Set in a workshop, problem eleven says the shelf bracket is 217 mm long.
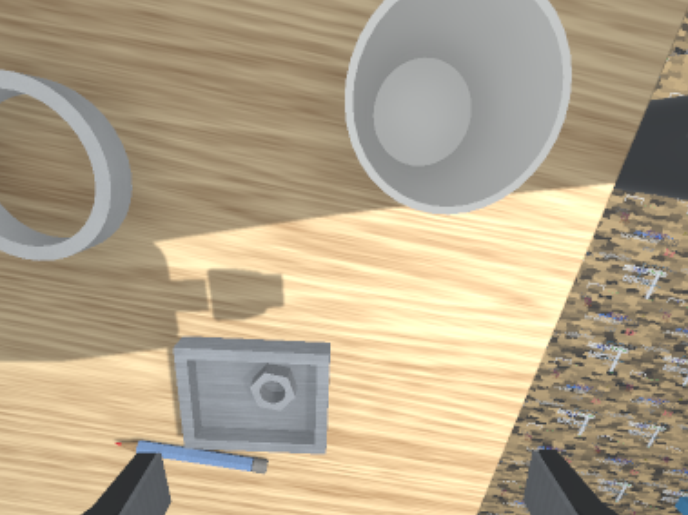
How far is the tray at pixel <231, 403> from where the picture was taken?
~281 mm
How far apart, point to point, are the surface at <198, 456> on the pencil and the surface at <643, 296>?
~1132 mm
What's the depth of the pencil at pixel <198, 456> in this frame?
~284 mm
